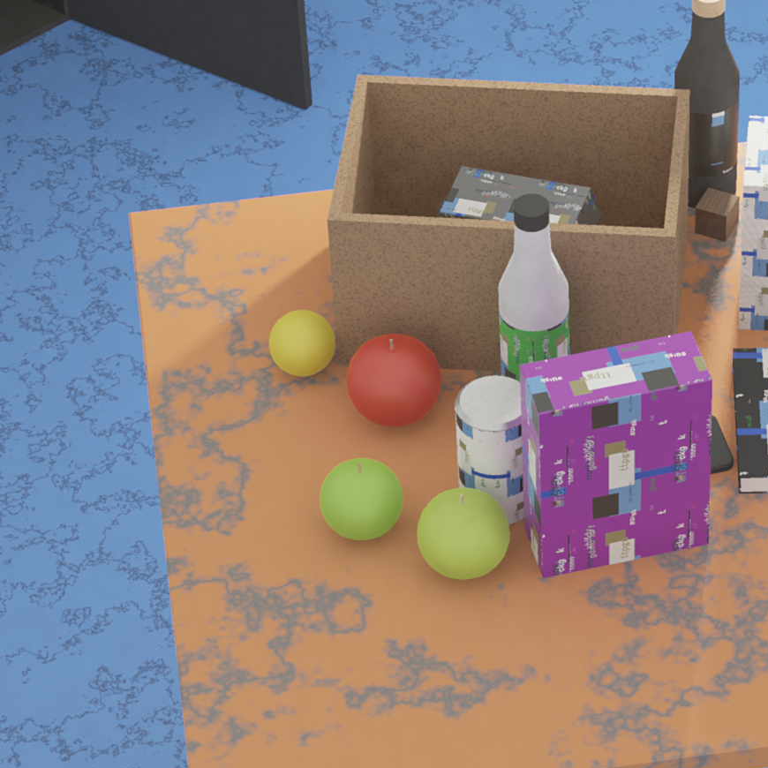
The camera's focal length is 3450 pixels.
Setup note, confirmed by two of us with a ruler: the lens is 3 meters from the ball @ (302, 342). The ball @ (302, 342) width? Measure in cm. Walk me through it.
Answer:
Depth ≈ 300.0 cm (from the question)
Edges: (269, 342), (335, 342)
Size in the image = 335 - 269 = 66 px
Physical size = depth × size in the image / focal length = 300.0 × 66 / 3450 = 5.7 cm
